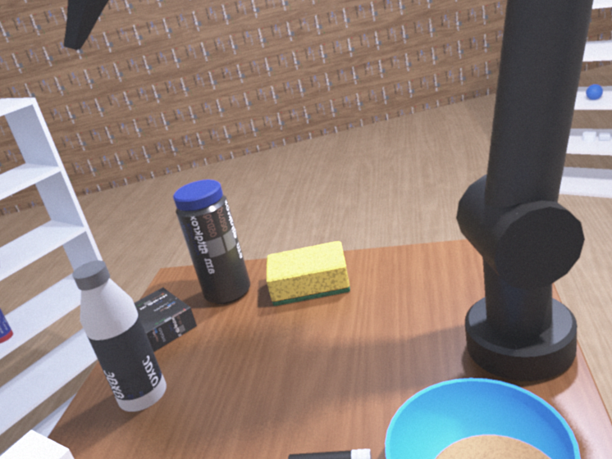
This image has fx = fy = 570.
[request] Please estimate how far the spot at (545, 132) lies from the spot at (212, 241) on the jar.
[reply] 14.9 inches.
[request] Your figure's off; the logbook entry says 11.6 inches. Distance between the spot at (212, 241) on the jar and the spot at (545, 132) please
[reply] 11.6 inches.
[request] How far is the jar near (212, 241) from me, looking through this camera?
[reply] 20 inches.
